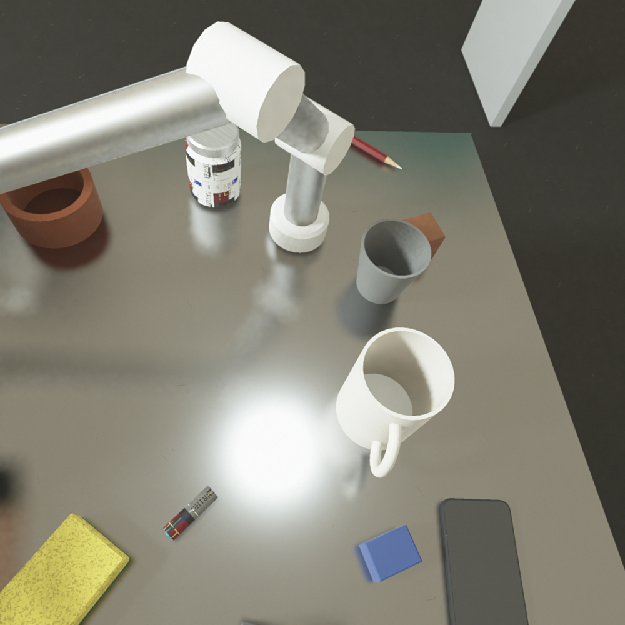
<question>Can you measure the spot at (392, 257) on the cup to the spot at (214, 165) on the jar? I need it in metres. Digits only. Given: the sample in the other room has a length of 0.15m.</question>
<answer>0.22</answer>
